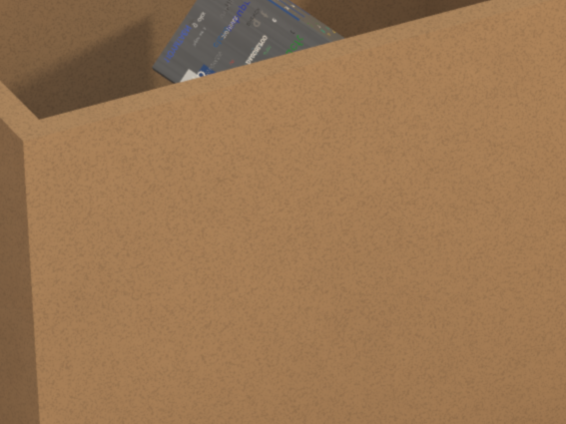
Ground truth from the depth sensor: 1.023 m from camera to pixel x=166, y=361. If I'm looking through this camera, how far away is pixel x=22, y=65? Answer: 1.142 m
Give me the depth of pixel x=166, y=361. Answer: 1.023 m
